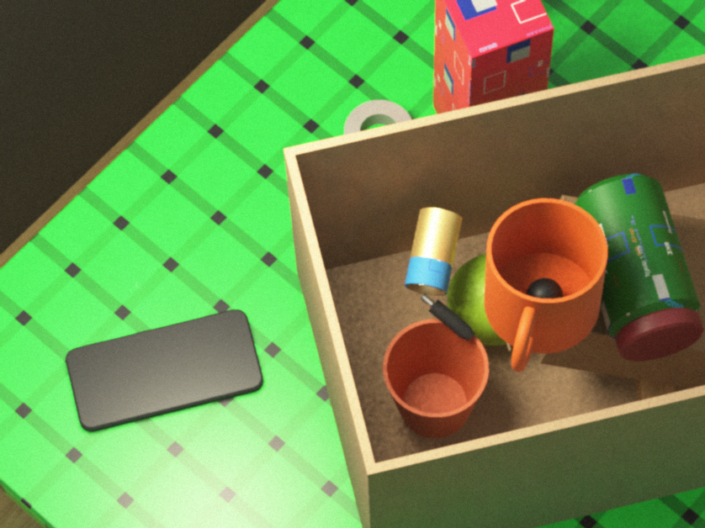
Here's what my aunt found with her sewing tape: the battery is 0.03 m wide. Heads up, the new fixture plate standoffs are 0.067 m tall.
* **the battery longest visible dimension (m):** 0.06
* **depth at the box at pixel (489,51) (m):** 1.69
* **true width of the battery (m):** 0.03
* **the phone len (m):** 0.14
